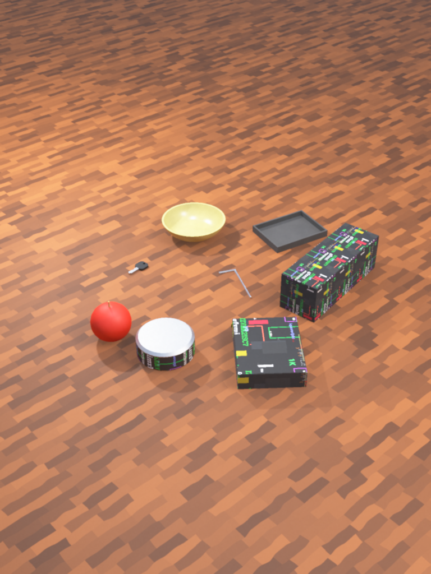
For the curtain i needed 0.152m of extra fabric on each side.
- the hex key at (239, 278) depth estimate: 1.278m
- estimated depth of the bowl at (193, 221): 1.413m
